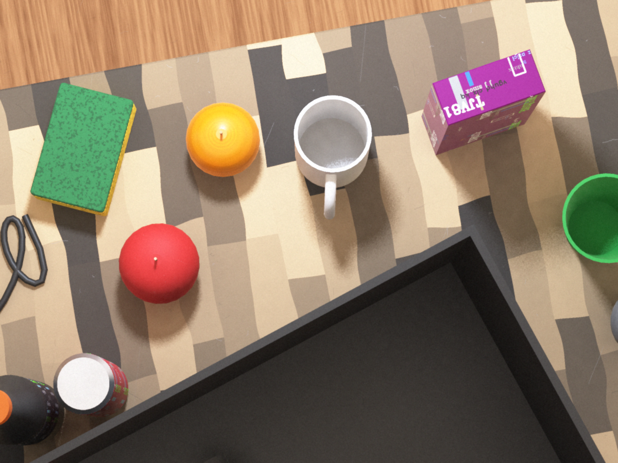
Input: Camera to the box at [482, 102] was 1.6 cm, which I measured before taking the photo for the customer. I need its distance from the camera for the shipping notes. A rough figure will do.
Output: 1.6 cm can't be right. It looks like about 1.6 meters.
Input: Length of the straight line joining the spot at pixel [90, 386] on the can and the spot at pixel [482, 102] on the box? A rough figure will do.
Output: Roughly 0.4 meters.
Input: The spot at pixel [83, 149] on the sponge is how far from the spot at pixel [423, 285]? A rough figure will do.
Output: The distance is about 0.3 meters.
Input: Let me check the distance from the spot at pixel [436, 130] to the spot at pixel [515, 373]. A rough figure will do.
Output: roughly 0.2 meters
